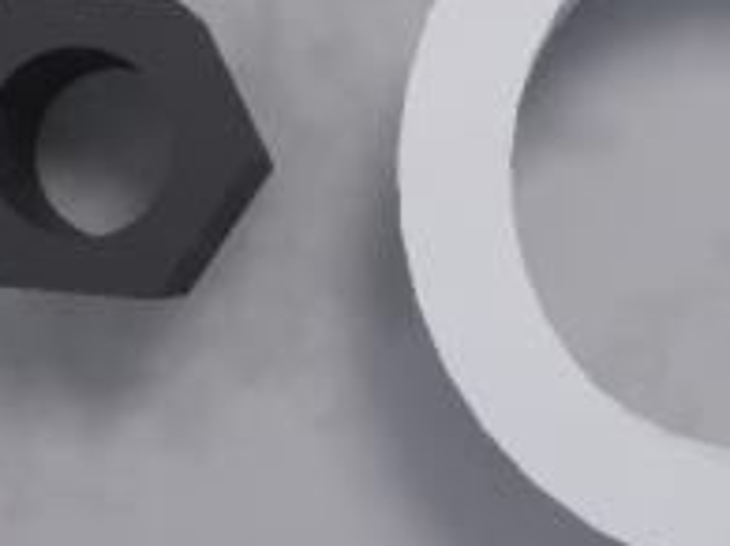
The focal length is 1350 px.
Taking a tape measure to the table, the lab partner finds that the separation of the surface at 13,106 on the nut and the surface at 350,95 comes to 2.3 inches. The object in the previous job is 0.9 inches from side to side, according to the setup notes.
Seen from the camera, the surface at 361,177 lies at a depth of 9.7 inches.
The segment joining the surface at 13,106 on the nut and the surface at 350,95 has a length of 2.3 inches.
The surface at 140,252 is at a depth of 8.8 inches.
